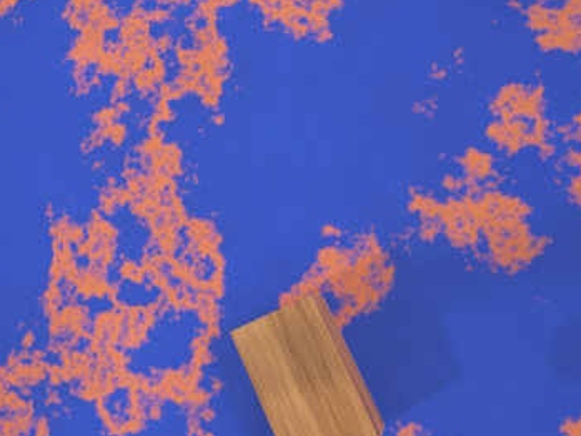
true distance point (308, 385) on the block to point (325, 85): 100mm
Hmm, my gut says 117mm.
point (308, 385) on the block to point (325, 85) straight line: 100mm
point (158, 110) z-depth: 248mm
